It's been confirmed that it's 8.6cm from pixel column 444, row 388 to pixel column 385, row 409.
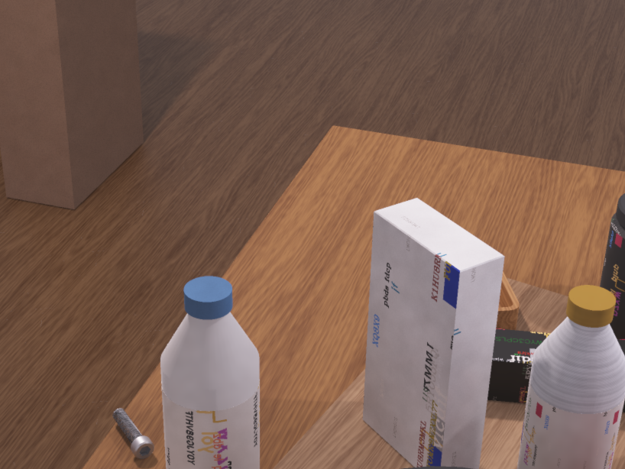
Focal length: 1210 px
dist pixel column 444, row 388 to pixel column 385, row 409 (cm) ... 8.6
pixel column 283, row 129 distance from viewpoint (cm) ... 320.3
